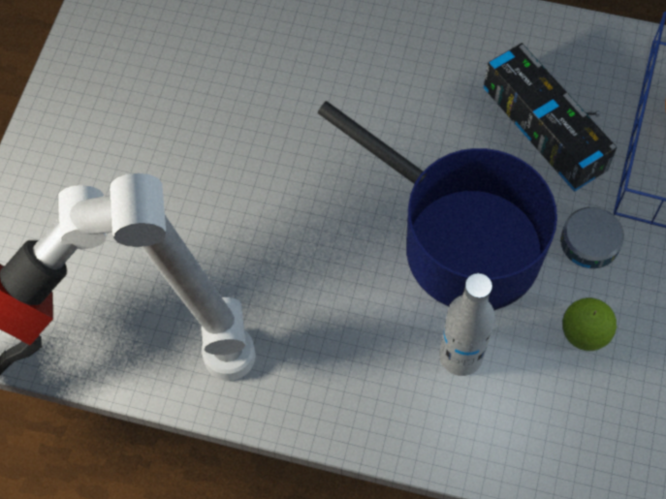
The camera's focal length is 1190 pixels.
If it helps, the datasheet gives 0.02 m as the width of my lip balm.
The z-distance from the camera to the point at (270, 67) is 1.83 m.
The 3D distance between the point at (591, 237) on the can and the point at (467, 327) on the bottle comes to 0.29 m.
